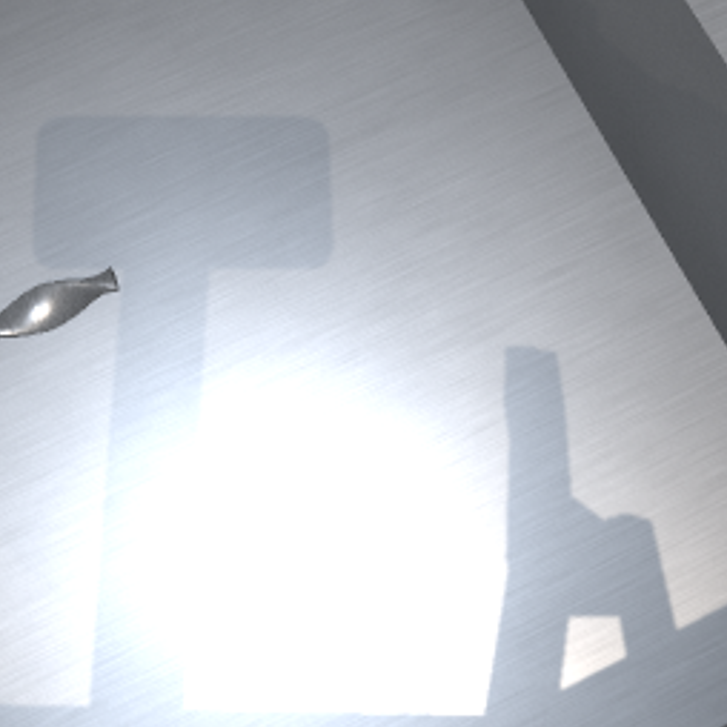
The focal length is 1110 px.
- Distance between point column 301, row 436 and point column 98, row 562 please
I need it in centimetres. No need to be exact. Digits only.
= 4
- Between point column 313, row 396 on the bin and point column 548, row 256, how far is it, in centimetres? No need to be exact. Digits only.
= 5
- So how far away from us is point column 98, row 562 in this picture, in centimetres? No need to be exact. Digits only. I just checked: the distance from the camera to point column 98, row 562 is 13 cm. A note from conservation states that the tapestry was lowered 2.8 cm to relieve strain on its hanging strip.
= 13
